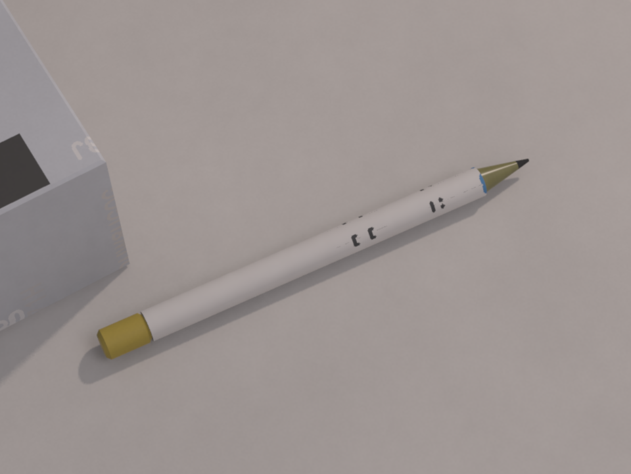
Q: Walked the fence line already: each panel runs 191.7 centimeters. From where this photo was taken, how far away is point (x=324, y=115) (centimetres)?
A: 45.8
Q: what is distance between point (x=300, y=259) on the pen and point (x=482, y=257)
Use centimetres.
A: 5.2
